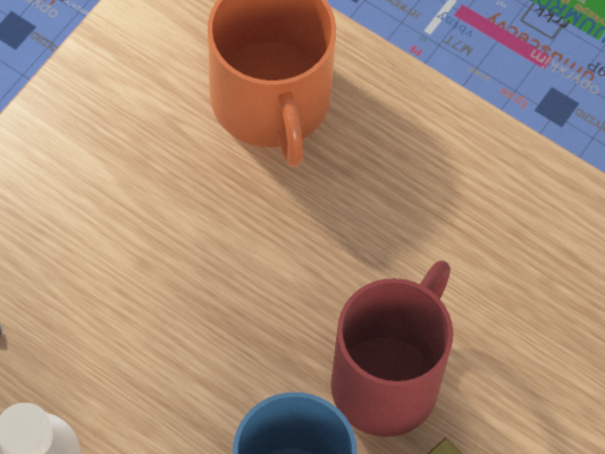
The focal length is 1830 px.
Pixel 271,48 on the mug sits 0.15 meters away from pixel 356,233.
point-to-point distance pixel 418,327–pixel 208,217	0.17 meters
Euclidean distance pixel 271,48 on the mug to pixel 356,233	0.15 meters
